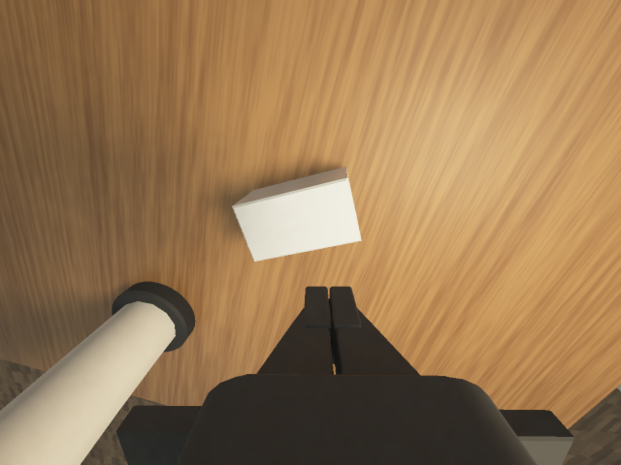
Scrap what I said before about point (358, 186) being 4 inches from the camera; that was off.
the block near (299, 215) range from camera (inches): 7
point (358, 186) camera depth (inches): 9
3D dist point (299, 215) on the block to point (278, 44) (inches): 5
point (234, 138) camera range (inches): 8
